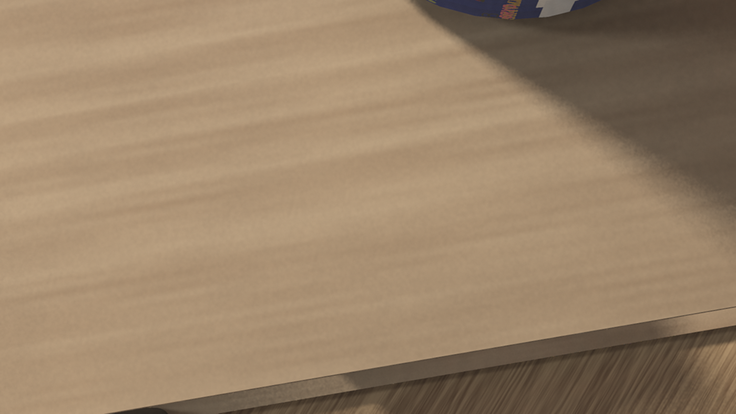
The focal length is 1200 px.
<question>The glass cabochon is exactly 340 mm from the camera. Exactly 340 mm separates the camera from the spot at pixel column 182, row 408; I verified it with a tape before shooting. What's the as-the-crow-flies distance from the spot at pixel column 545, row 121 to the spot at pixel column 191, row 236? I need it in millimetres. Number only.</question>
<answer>51</answer>
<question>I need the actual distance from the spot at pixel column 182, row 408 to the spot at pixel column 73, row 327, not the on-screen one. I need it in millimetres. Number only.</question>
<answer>185</answer>
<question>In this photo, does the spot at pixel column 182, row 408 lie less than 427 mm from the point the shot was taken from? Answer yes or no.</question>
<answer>Yes.</answer>
